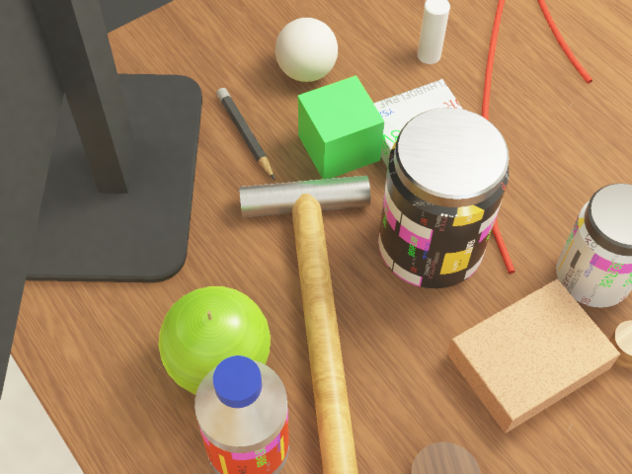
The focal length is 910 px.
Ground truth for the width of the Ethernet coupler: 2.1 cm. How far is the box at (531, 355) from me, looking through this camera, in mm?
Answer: 686 mm
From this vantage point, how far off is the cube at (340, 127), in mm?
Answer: 764 mm
